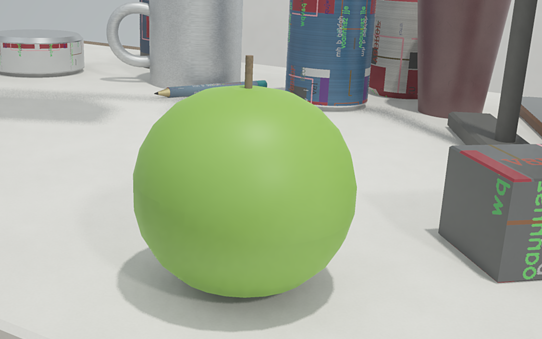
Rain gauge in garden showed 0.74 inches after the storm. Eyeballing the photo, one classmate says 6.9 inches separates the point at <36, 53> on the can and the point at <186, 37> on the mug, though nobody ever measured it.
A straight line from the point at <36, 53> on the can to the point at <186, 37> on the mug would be 5.6 inches long.
